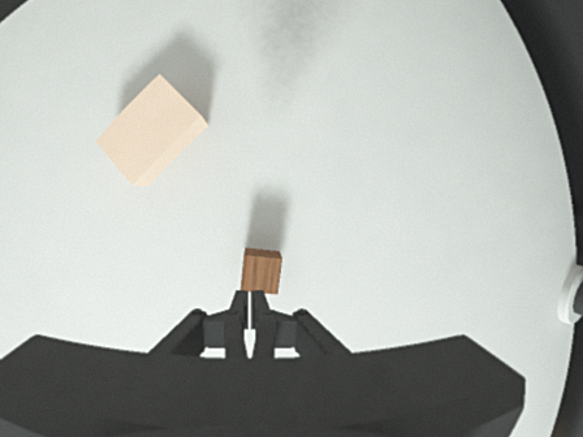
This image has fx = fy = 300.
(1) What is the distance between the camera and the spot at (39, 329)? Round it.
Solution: 23 centimeters
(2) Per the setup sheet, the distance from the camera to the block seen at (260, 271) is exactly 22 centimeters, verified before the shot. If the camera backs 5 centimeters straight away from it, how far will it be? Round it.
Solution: 27 centimeters
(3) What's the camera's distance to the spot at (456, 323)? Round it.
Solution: 28 centimeters
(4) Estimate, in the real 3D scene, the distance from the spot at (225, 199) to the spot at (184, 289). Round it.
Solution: 9 centimeters
